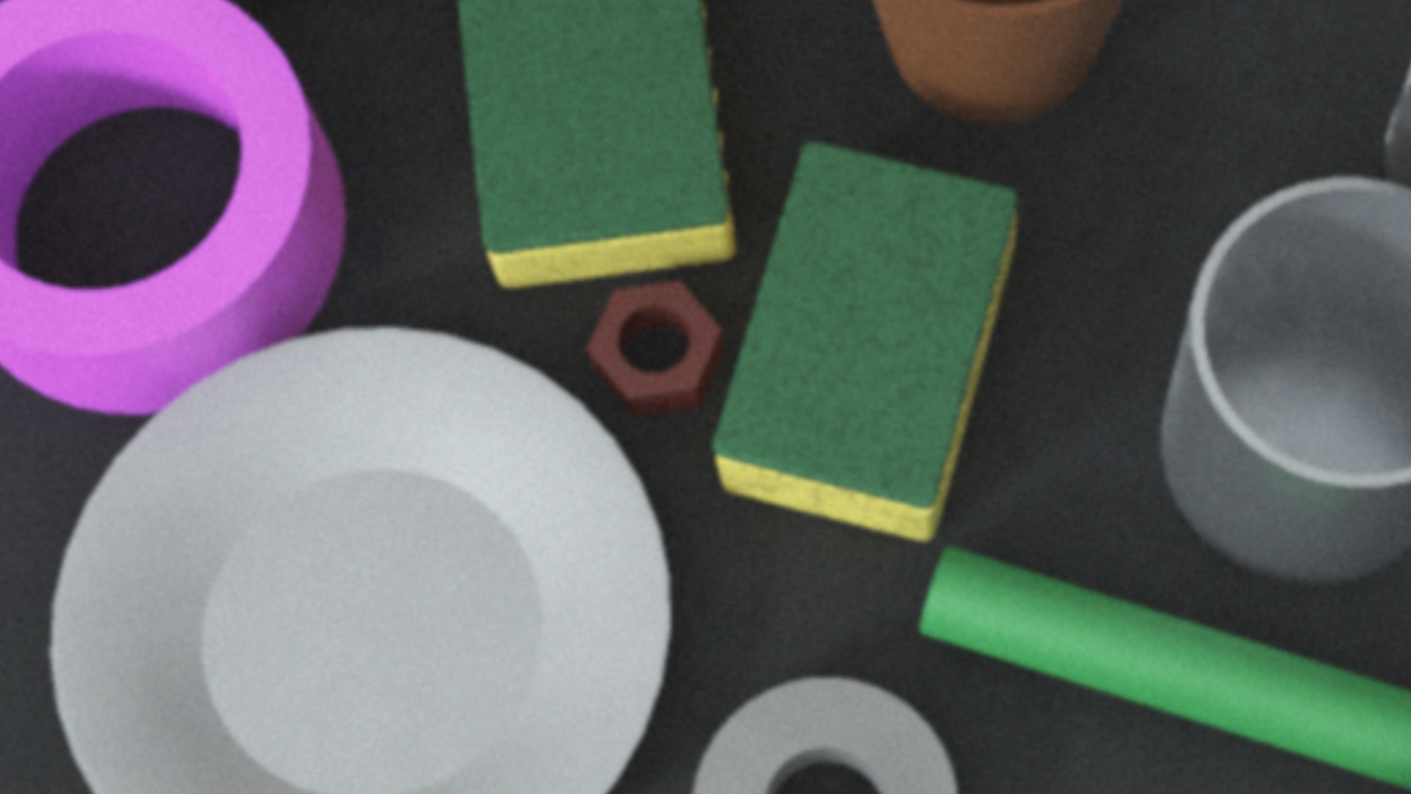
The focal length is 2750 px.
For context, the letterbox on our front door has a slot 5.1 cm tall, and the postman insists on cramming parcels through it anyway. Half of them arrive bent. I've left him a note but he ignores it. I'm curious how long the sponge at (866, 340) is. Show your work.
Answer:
Depth ≈ 74.9 cm
Edge pixels: (818, 512), (913, 166)
Span in the image = √((913 − 818)² + (512 − 166)²) = 359 px
Physical span = depth × span in the image ÷ focal length = 74.9 × 359 ÷ 2750 = 9.8 cm
